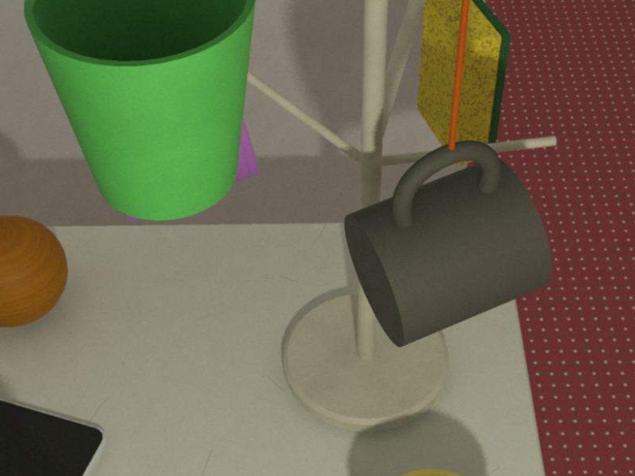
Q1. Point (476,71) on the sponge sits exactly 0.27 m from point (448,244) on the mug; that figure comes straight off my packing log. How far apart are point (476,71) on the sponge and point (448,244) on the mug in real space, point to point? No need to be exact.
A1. It comes to 0.27 m.

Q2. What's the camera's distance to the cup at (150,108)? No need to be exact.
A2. 0.45 m.

